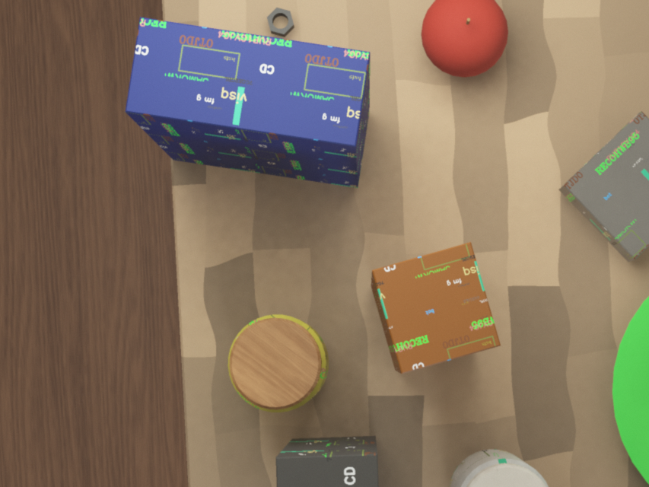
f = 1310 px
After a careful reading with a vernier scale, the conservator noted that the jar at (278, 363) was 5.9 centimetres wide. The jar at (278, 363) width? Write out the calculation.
Physical size = 5.9 cm (as stated)
There's nothing to calculate: the width is 5.9 cm.
